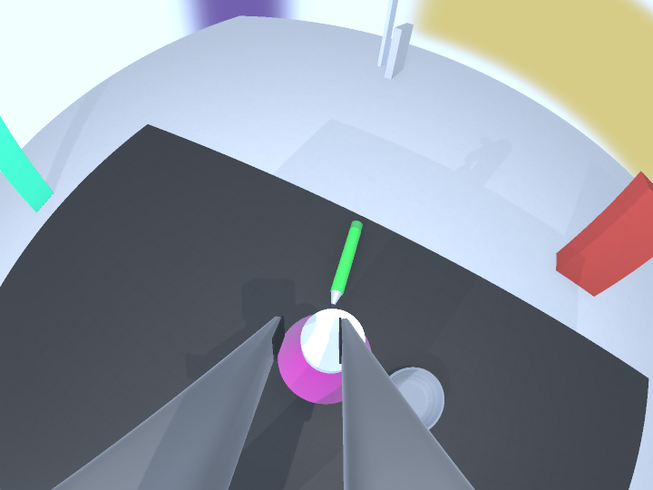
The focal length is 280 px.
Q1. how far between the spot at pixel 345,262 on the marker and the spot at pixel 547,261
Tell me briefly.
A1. My estimate is 181.6 cm.

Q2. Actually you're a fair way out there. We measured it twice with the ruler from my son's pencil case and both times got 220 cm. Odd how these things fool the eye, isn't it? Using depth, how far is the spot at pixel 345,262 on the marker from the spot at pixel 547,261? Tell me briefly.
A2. It comes to 220 cm.

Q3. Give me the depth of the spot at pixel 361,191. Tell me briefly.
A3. It's 195.2 cm away.

